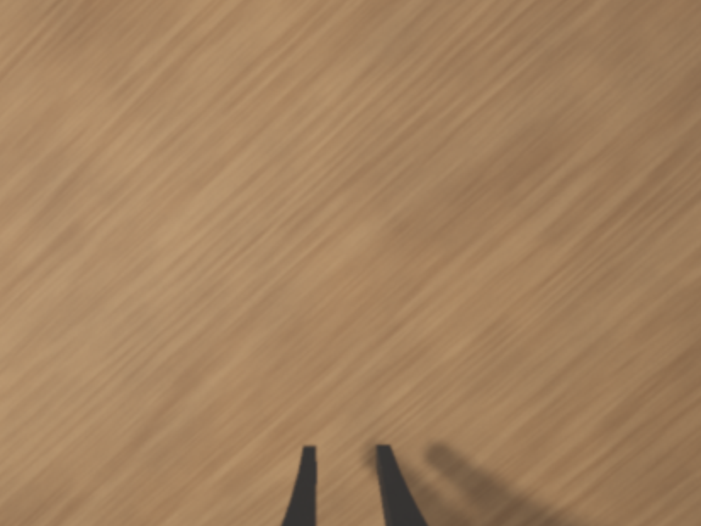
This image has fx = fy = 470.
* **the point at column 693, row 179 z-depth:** 19.3 cm.
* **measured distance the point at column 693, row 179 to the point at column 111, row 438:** 24.9 cm.
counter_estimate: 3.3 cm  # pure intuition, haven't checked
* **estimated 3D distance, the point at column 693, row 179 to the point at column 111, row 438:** 24.9 cm.
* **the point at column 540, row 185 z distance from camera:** 19.2 cm.
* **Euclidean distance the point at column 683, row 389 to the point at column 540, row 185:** 9.5 cm.
